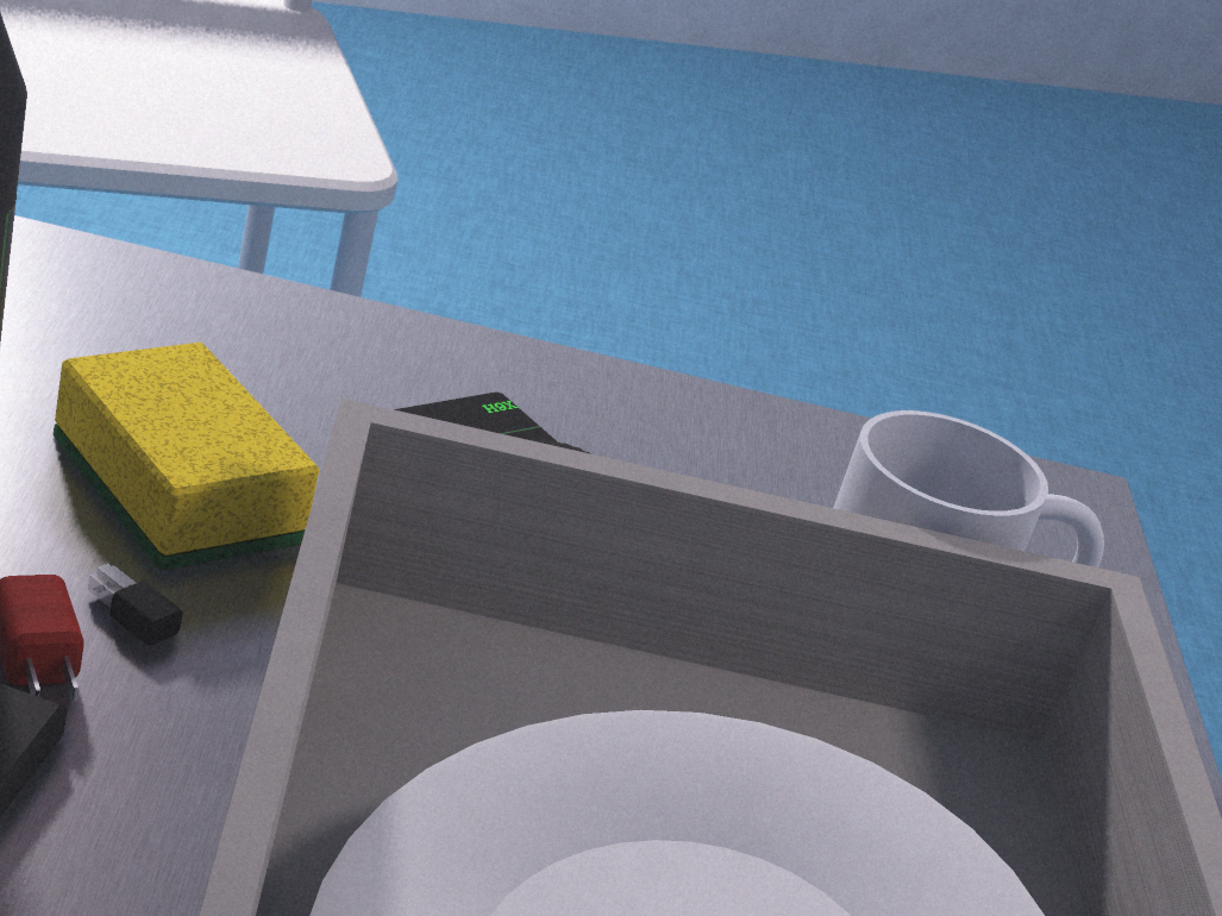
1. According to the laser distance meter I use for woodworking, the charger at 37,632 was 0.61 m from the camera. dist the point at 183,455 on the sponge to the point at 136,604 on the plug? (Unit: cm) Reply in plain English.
I get 5.9 centimeters.
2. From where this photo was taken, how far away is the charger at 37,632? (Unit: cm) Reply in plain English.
The depth is 61 centimeters.
